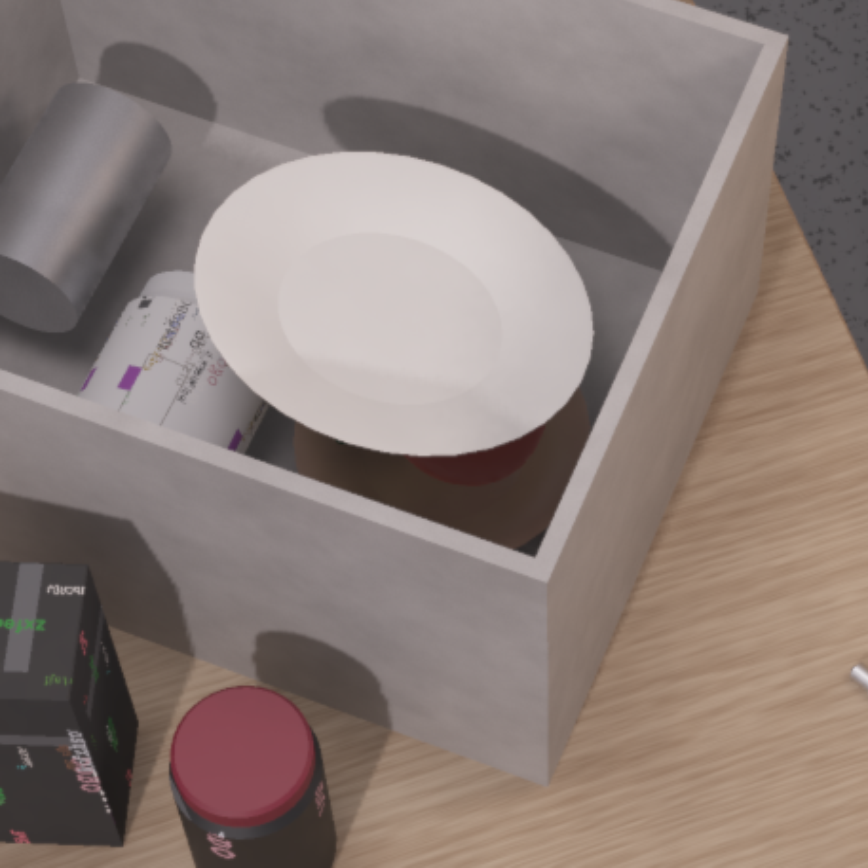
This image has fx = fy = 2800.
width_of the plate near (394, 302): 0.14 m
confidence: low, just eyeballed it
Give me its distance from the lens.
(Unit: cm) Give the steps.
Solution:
True span: about 18.6 cm
Edge pixels: (206, 231), (582, 376)
Apparent span = sqrt((582 - 206)^2 + (376 - 231)^2) = 403 px
Distance from the camera = focal length * true span / apparent span = 2800 * 18.6 / 403 = 129.2 cm
